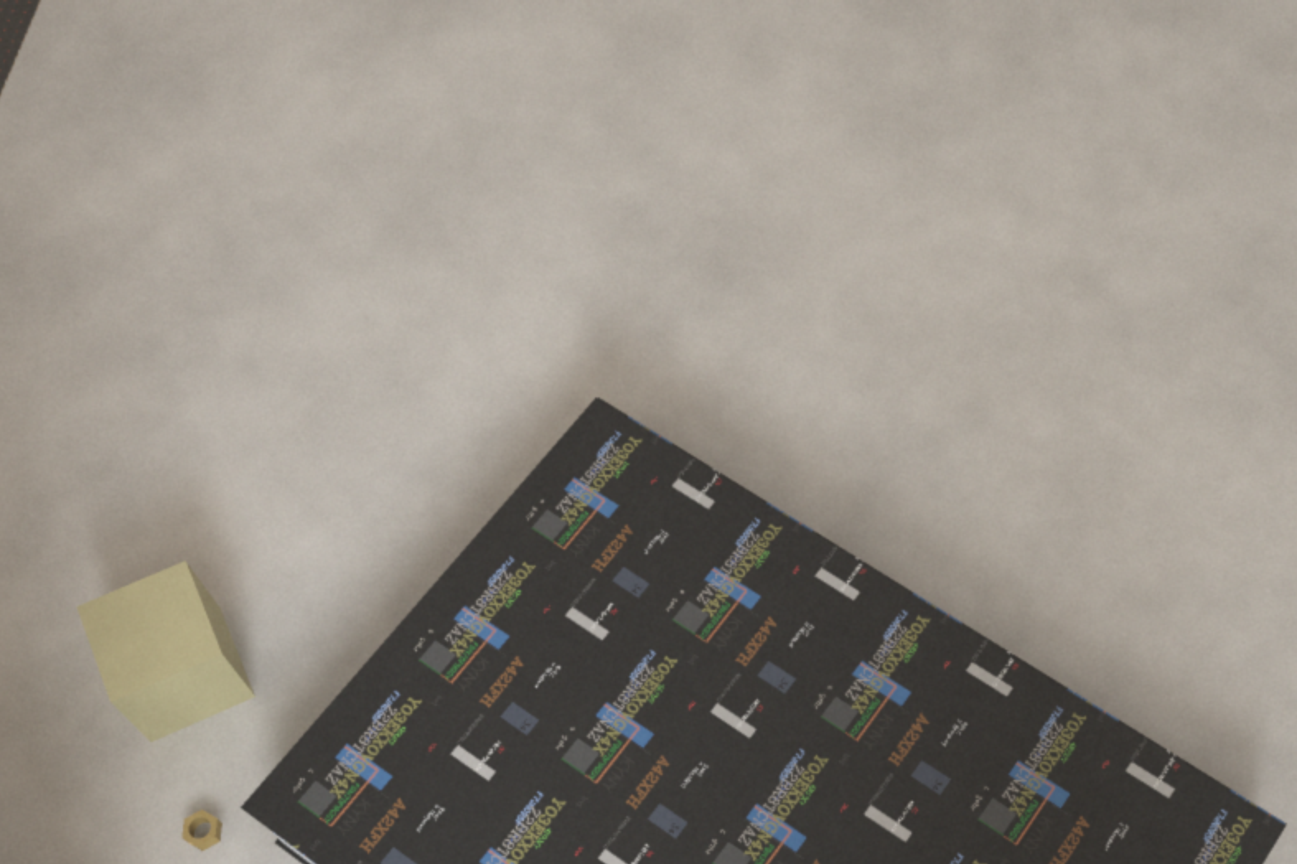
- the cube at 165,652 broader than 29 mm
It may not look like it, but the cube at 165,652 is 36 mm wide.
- Yes.
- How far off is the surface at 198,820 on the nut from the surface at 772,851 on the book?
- About 169 mm.
